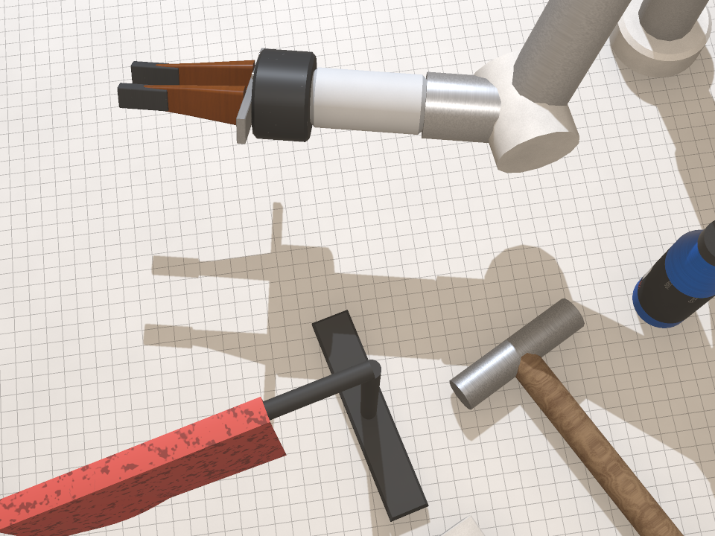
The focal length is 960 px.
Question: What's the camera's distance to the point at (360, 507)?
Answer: 71 cm

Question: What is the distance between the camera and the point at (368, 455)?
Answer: 71 cm

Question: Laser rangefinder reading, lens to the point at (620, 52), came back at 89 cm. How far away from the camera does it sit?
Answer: 89 cm

